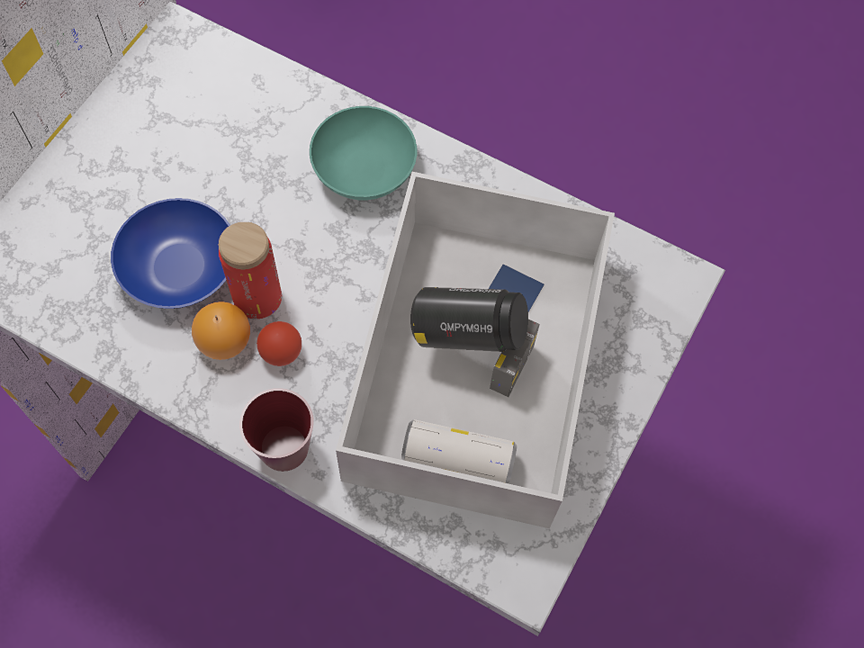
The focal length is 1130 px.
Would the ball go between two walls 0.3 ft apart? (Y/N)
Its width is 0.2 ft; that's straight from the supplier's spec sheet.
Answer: Y
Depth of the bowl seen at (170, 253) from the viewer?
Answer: That's 5.5 ft.
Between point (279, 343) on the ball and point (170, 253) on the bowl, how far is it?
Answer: I get 0.8 ft.
